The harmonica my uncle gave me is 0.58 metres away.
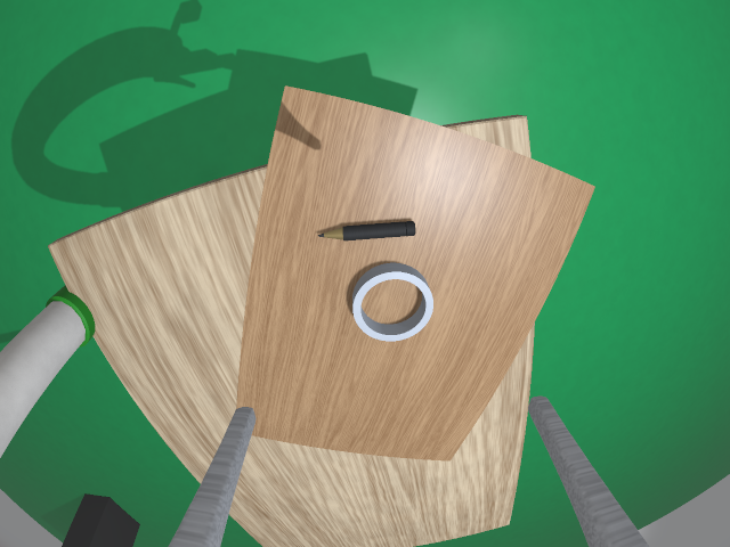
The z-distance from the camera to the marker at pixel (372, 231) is 0.4 metres.
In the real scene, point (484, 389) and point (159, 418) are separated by 0.54 metres, point to point.
